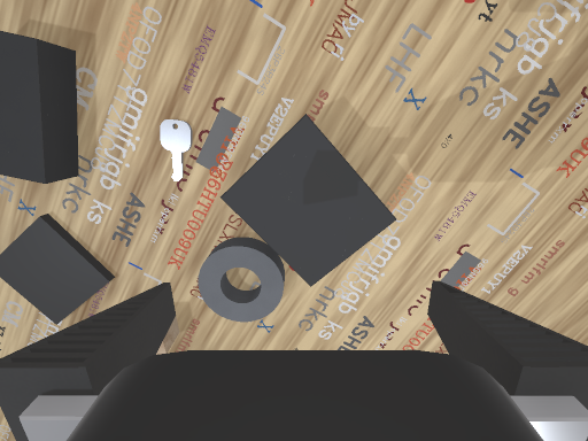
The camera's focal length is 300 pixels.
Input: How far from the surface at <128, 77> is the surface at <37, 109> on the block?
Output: Around 5.8 centimetres.
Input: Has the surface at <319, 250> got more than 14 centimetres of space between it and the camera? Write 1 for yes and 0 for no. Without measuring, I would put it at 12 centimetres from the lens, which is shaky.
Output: 1.
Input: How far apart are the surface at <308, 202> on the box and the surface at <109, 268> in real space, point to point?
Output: Around 18.6 centimetres.
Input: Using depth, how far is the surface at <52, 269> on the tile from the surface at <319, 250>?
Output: Around 22.3 centimetres.
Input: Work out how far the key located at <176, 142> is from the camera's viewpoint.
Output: Around 21.5 centimetres.
